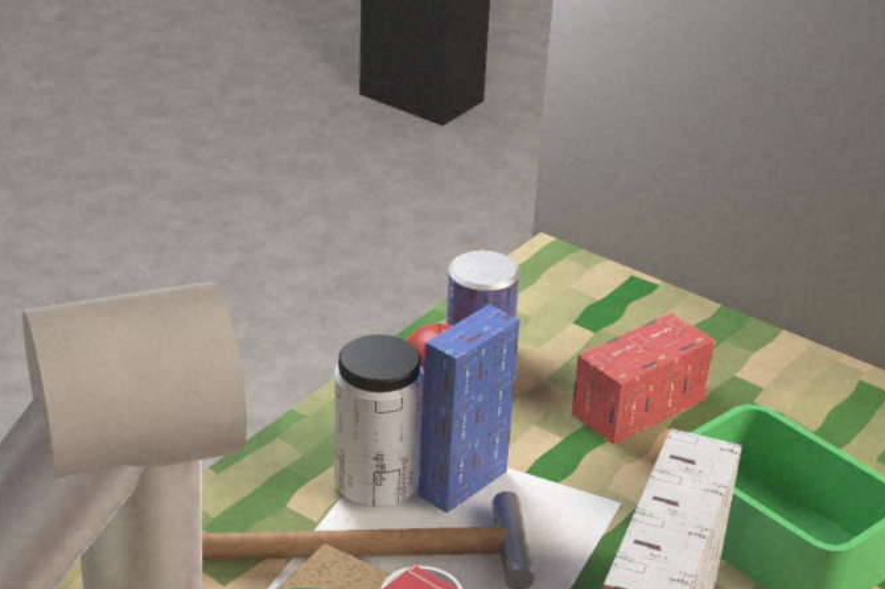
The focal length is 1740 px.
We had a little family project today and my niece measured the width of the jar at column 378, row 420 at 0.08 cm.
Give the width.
About 0.08 m, going by the photo. Is 0.08 cm a typo?
